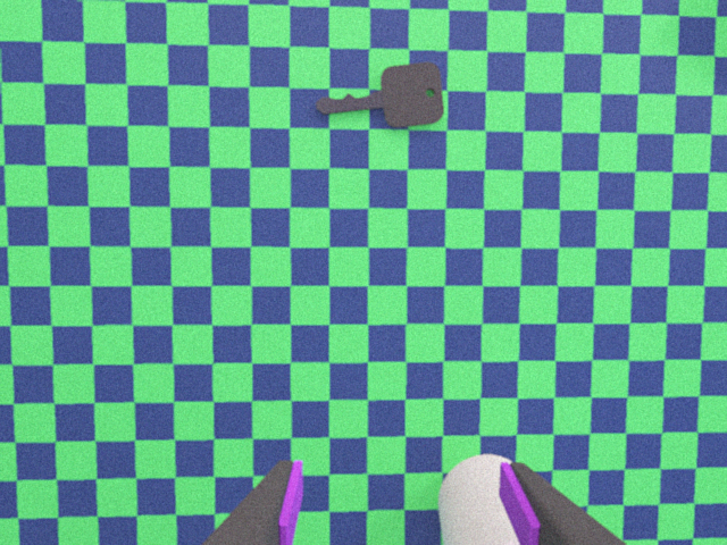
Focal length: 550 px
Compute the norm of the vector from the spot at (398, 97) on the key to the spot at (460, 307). 0.099m
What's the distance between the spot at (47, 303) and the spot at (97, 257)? 0.031m
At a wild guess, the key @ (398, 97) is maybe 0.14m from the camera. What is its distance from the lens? 0.245m
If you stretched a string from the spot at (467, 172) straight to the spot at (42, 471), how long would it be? 0.237m
